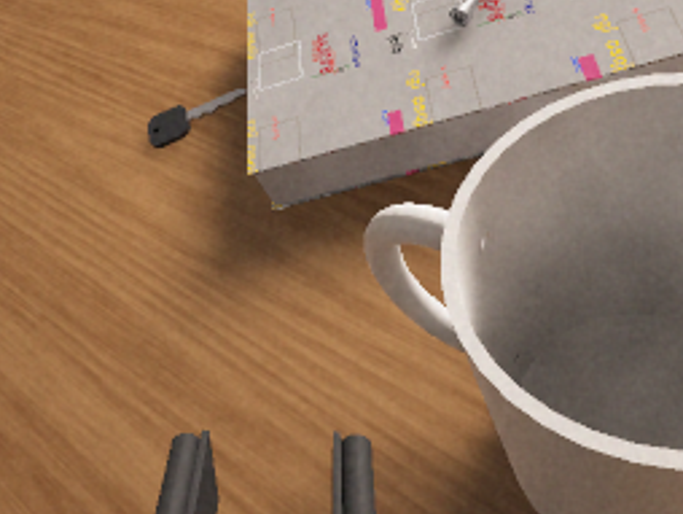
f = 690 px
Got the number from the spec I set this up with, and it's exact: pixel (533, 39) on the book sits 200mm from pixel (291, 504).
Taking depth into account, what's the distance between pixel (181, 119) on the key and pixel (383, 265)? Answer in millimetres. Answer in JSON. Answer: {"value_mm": 206}
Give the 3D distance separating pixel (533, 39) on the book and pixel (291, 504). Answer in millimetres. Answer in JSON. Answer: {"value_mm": 200}
